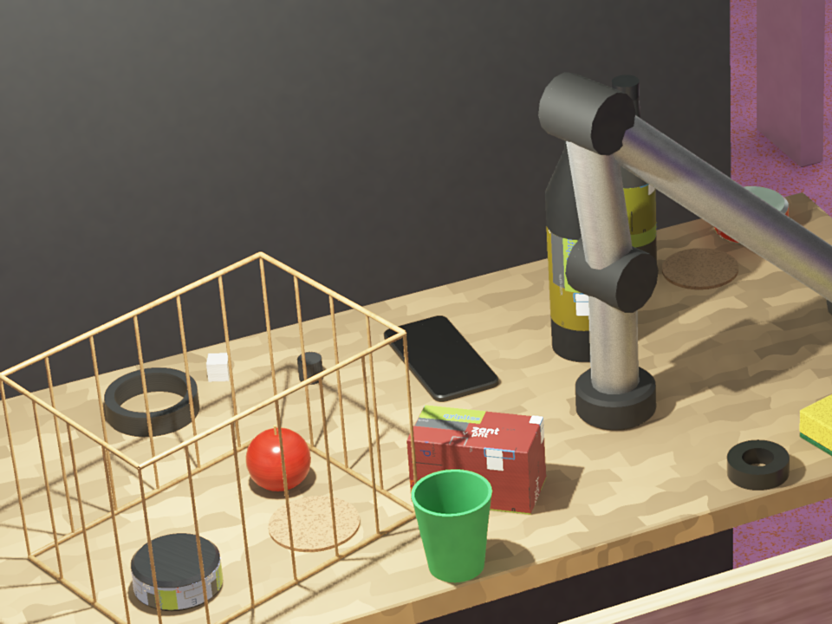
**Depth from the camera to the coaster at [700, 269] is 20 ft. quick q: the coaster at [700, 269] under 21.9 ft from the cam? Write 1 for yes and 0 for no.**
1

